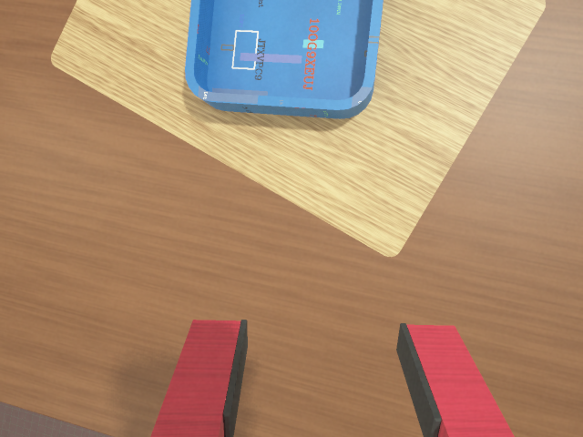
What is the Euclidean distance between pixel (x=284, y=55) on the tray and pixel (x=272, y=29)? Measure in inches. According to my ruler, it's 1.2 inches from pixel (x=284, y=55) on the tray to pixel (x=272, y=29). 1.2 inches
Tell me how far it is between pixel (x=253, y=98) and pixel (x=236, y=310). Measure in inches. 8.7 inches
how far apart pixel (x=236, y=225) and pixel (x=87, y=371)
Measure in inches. 9.6 inches
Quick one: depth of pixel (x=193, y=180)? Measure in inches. 18.2 inches
